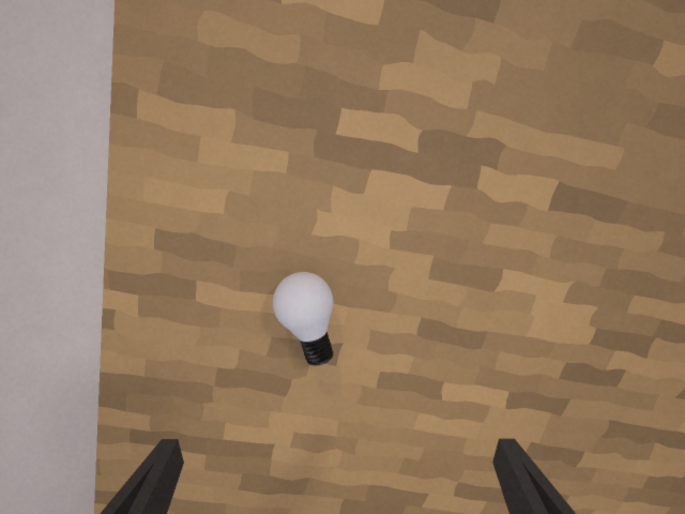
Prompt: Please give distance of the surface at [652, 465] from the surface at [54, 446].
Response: Just about 0.304 m.

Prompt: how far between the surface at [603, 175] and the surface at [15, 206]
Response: I get 0.232 m.

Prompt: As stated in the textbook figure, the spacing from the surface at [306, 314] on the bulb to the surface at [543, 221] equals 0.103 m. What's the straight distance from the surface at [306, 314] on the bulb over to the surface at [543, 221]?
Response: Straight line: 0.103 m.

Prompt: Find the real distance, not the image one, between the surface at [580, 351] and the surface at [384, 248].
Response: It comes to 0.106 m.

